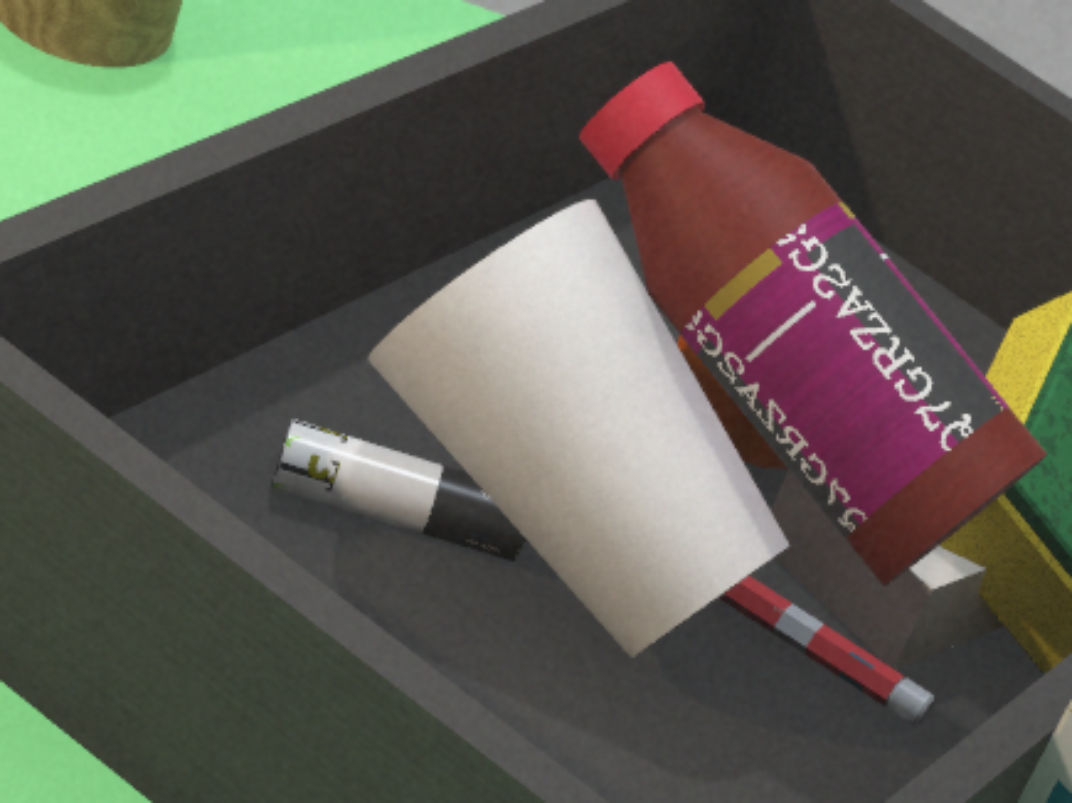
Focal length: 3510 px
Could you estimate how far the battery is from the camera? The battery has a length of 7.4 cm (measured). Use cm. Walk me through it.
True size = 7.4 cm (as stated)
Endpoints: (283, 453), (513, 525)
Size in the image = √((513 − 283)² + (525 − 453)²) = 241 px
Depth = focal length × true size ÷ size in the image = 3510 × 7.4 ÷ 241 = 107.8 cm
